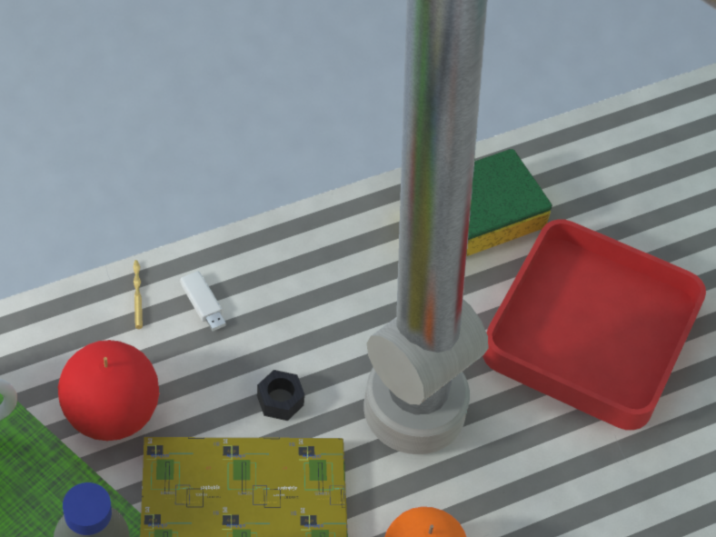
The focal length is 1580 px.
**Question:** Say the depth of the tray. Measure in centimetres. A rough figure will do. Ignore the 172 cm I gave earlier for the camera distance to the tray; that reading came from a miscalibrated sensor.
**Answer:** Close to 125 cm.

